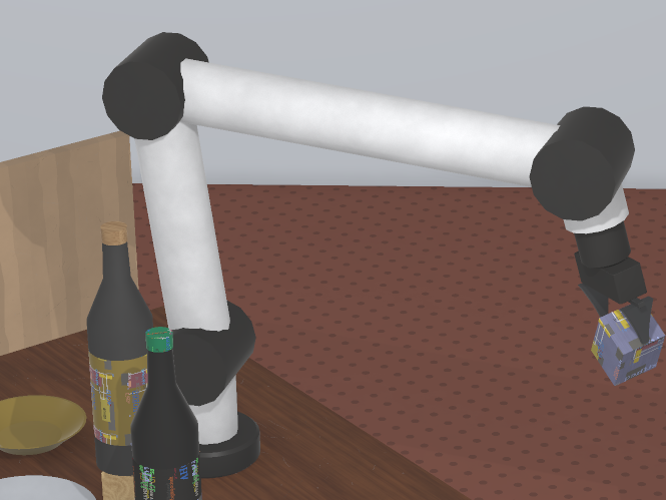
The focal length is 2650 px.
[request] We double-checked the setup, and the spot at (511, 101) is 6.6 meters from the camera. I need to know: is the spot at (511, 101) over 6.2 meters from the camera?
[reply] yes
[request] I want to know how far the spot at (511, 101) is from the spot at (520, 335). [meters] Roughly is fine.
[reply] 0.9
